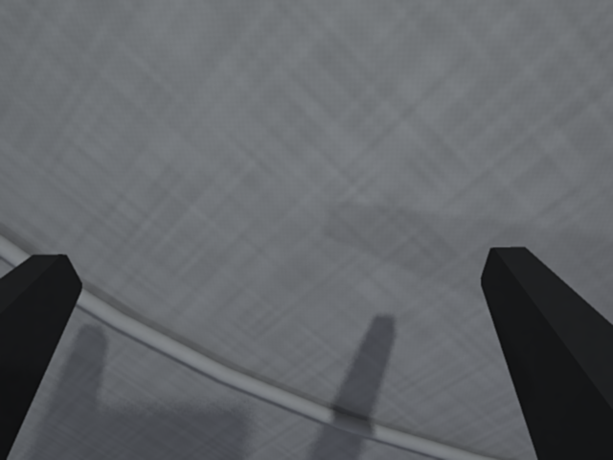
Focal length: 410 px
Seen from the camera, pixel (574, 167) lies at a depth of 11.3cm.
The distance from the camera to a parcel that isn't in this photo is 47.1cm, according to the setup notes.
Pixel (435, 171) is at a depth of 11.7cm.
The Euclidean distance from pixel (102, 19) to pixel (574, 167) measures 13.4cm.
